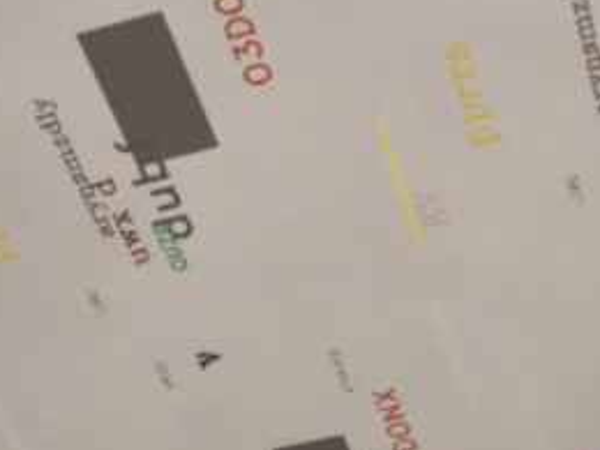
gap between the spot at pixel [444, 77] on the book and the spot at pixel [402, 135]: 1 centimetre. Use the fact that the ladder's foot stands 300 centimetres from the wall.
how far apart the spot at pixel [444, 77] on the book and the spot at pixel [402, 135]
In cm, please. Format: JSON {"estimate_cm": 1}
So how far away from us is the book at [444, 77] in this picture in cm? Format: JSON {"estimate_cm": 14.7}
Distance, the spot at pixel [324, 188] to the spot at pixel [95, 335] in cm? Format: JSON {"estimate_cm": 4.3}
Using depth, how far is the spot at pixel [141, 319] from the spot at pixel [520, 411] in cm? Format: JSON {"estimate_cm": 5.8}
